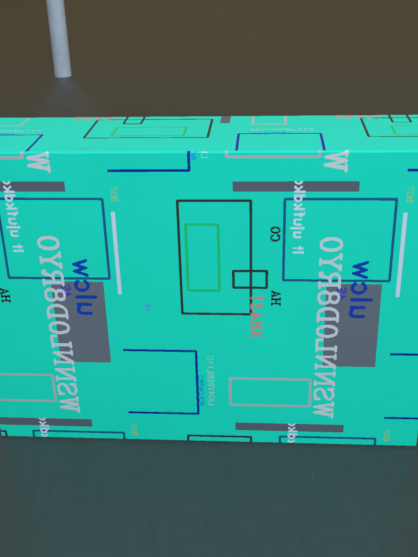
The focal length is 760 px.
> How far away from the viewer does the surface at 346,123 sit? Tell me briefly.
The camera depth at the surface at 346,123 is 0.36 meters.
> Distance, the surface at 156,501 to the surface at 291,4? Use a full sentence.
Between the surface at 156,501 and the surface at 291,4, the distance is 1.937 meters.
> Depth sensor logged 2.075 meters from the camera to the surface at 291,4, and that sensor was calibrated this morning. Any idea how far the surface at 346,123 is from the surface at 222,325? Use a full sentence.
Between the surface at 346,123 and the surface at 222,325, the distance is 0.113 meters.
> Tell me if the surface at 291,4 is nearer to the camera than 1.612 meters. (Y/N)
N.
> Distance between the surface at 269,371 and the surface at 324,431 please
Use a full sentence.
The straight-line distance between the surface at 269,371 and the surface at 324,431 is 0.046 meters.
